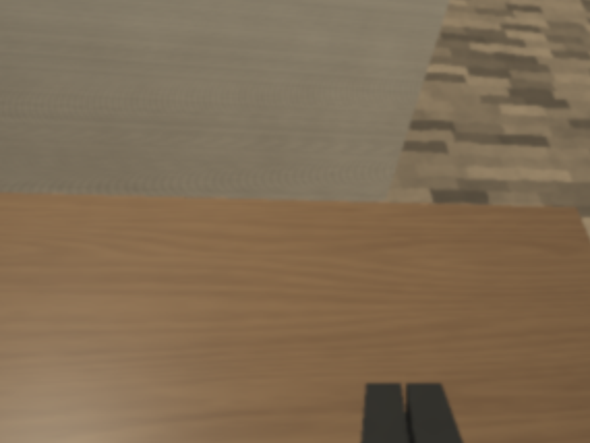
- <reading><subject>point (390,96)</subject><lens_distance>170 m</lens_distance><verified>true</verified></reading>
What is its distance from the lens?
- It looks closer to 0.7 m, so I'd double-check that 170 m.
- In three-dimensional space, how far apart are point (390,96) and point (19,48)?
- Roughly 0.38 m
